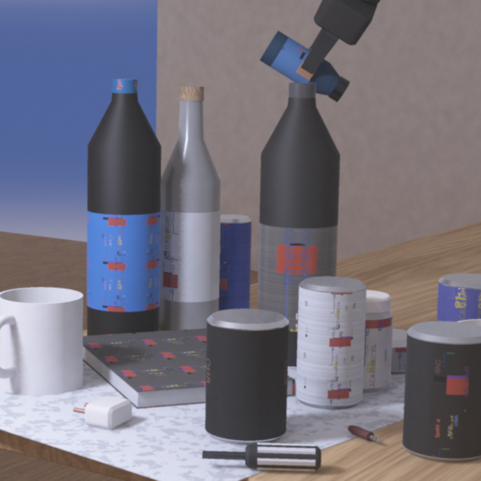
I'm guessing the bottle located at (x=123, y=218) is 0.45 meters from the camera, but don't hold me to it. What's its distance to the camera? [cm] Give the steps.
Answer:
True size ≈ 29.9 cm
Edge pixels: (123, 333), (124, 79)
Apparent size = √((124 − 123)² + (333 − 79)²) = 254 px
Focal length ≈ 1290 px
Depth = focal length × true size / apparent size = 1290 × 29.9 / 254 = 151.9 cm
